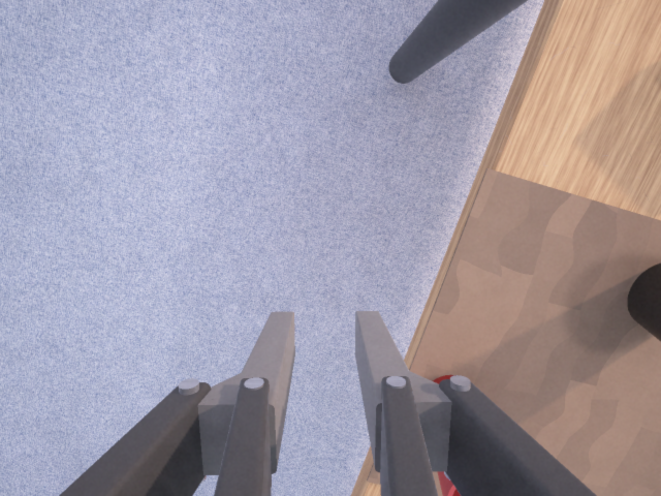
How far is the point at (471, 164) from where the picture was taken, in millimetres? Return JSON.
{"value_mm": 1170}
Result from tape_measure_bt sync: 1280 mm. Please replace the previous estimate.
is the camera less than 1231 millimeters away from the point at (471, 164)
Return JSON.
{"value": false}
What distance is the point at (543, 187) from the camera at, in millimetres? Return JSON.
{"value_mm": 310}
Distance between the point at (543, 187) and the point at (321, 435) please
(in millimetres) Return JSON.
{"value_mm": 1520}
